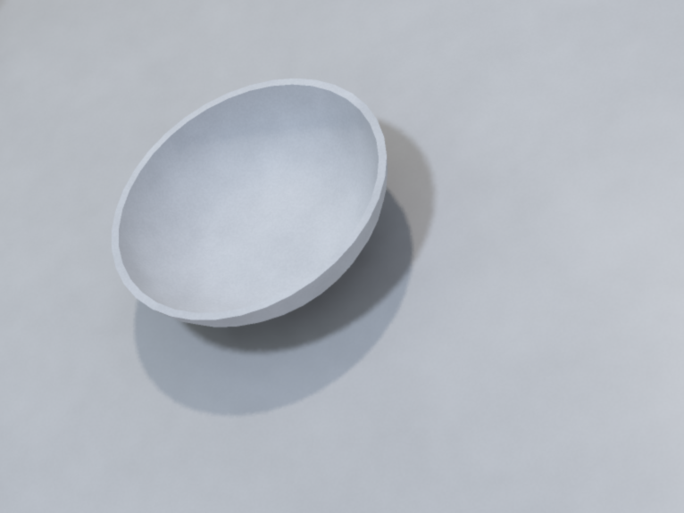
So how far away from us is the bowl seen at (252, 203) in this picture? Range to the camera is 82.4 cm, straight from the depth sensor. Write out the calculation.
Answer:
Distance ≈ 82.4 cm (as stated)
There's nothing to calculate: the depth is 82.4 cm.
